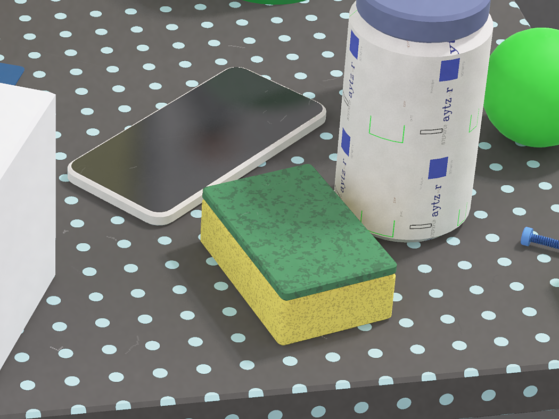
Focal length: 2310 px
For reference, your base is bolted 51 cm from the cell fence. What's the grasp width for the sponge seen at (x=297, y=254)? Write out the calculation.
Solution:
Depth ≈ 114.8 cm
Edges: (241, 294), (351, 211)
Span in pixels = sqrt((351 - 241)^2 + (294 - 211)^2) = 138 px
True span = depth * span in pixels / focal length = 114.8 * 138 / 2310 = 6.9 cm
